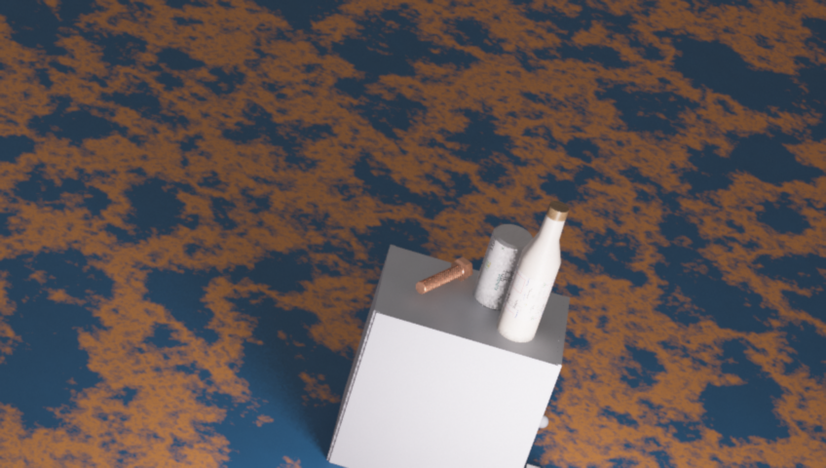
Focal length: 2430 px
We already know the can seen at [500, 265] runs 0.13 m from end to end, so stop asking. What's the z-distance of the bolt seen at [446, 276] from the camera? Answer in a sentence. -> The range from the camera to the bolt seen at [446, 276] is 3.61 m.
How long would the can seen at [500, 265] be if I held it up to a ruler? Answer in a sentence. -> The overall length of the can seen at [500, 265] works out to 0.13 m.
